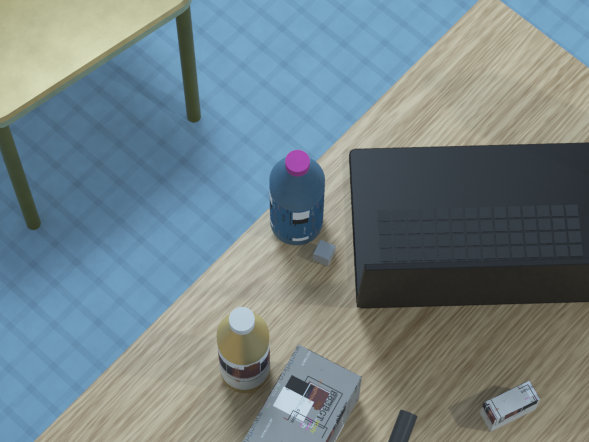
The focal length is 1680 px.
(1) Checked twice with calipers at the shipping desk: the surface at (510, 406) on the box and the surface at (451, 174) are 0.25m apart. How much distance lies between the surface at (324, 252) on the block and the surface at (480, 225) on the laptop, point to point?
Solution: 0.16m
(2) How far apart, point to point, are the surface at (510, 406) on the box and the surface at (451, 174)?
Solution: 0.25m
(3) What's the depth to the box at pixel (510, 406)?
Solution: 1.54m
